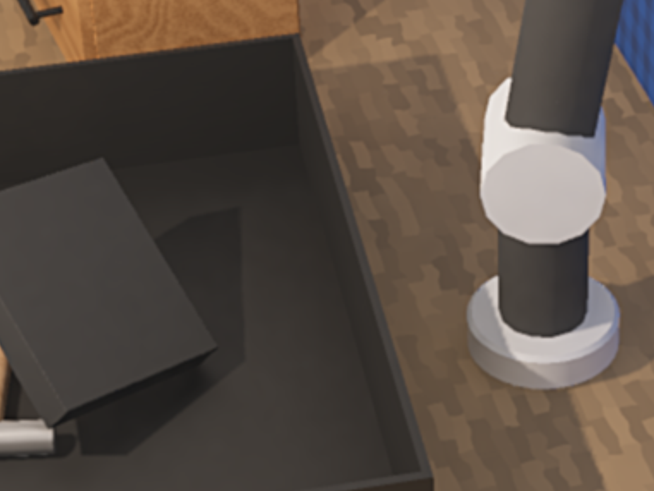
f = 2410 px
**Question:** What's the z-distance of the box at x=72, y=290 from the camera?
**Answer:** 192 centimetres

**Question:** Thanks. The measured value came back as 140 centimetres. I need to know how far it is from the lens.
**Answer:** 140 centimetres

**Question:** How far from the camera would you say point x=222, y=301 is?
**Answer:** 150 centimetres

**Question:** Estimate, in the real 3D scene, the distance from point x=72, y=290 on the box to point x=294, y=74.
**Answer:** 27 centimetres

